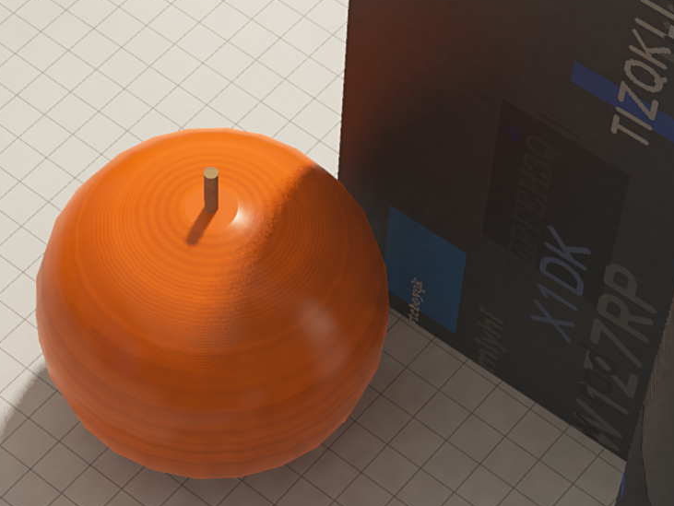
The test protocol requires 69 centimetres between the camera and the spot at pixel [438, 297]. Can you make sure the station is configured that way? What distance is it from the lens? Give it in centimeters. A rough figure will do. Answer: 46 centimetres.
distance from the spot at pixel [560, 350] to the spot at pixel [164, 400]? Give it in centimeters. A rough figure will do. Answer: 8 centimetres.
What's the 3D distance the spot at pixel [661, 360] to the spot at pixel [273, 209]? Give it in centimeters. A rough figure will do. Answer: 15 centimetres.
